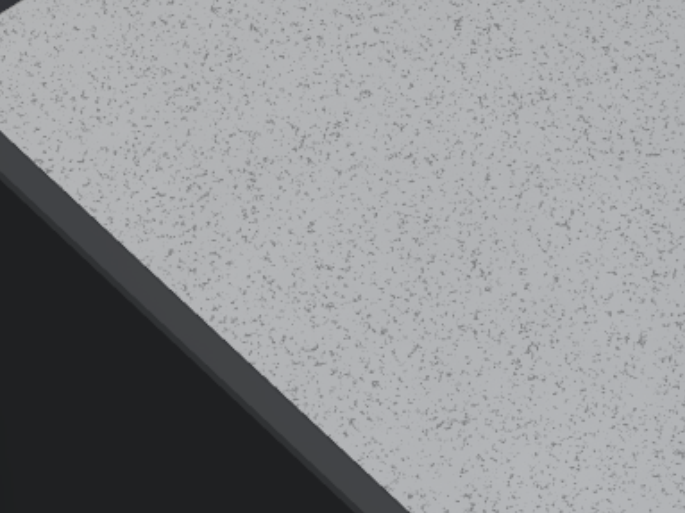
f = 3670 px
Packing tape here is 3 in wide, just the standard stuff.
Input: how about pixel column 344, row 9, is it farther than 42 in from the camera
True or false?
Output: true
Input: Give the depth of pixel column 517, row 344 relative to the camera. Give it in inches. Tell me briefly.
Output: 47 in from the camera.
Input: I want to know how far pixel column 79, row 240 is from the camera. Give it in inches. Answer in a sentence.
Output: It's roughly 30 in from the lens.
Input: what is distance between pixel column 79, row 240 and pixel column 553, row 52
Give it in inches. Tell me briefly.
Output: ~21 in
